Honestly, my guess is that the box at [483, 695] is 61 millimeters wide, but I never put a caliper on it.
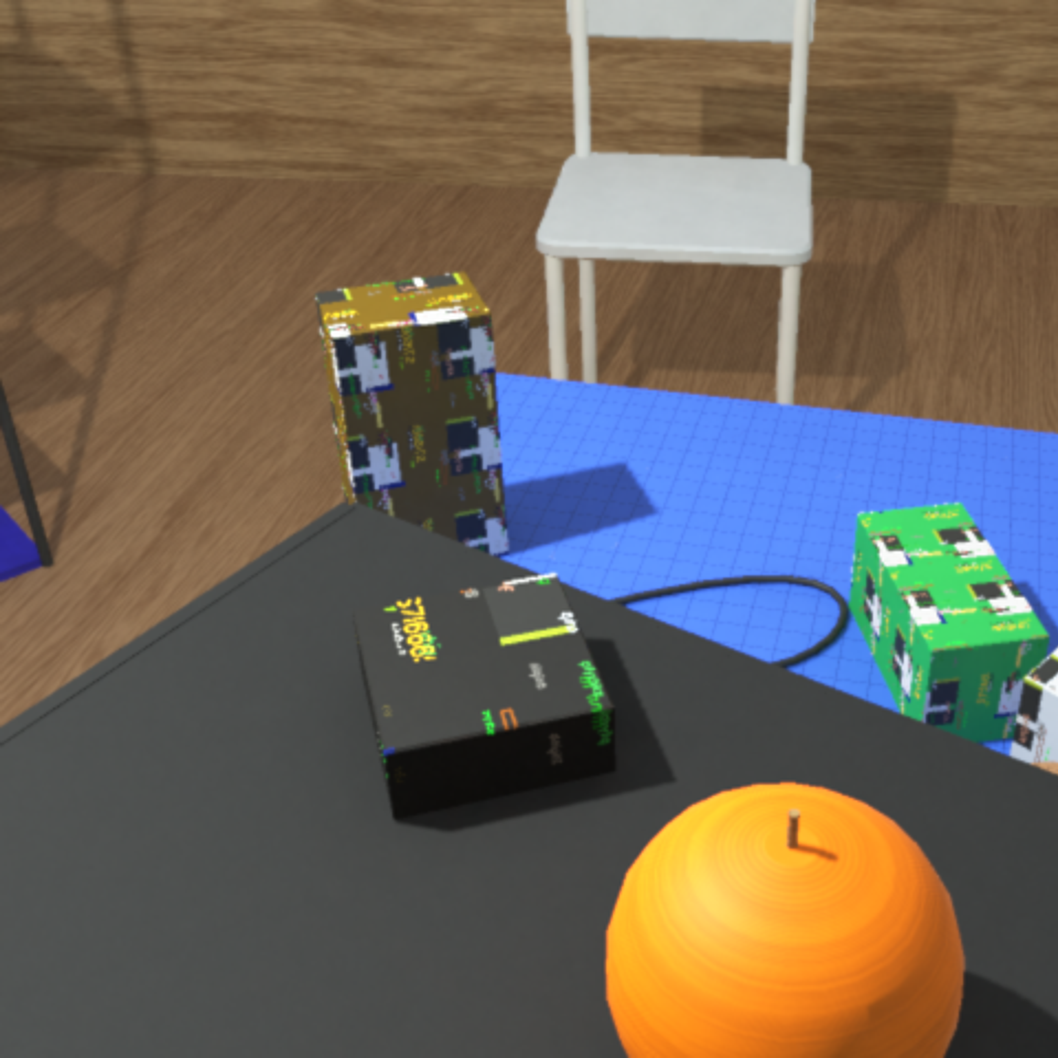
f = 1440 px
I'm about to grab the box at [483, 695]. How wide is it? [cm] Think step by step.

Depth ≈ 43.7 cm
Edge pixels: (370, 715), (597, 666)
Span in the image = √((597 - 370)² + (715 - 666)²) = 232 px
Real span = depth × span in the image / focal length = 43.7 × 232 / 1440 = 7.0 cm
